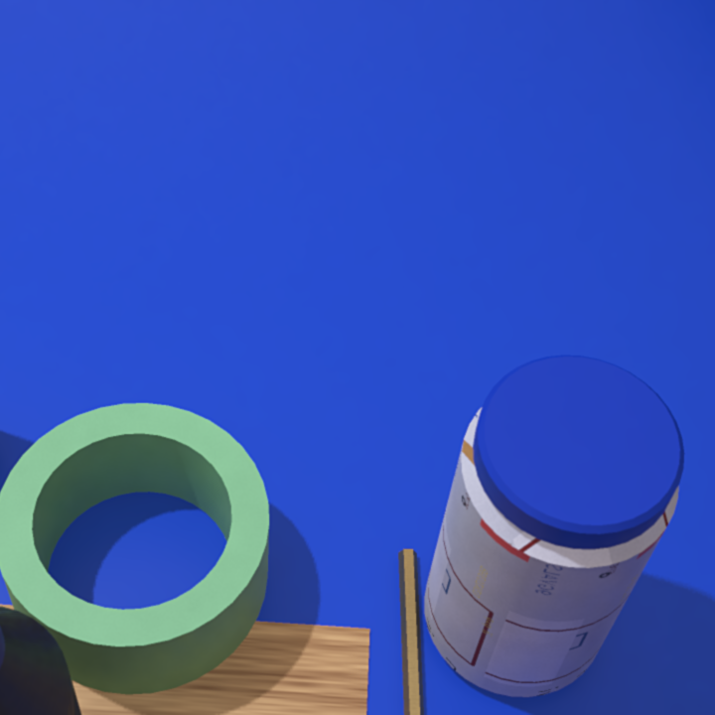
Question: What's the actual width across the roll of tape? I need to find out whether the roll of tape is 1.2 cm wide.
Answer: 10.2 cm.

